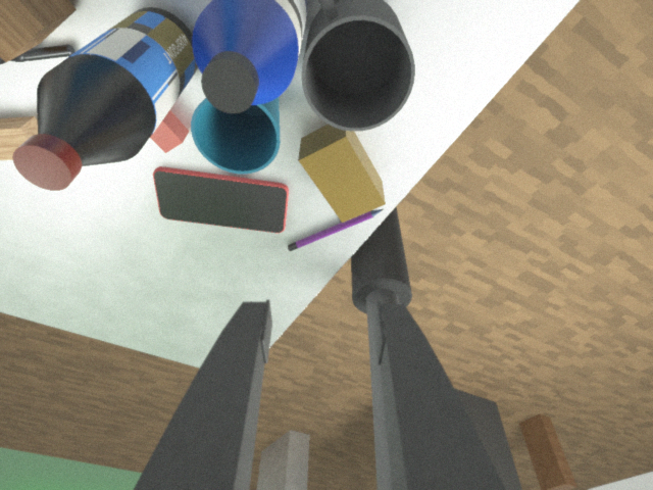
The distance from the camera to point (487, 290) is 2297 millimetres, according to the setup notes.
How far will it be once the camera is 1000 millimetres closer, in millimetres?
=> 1297 millimetres
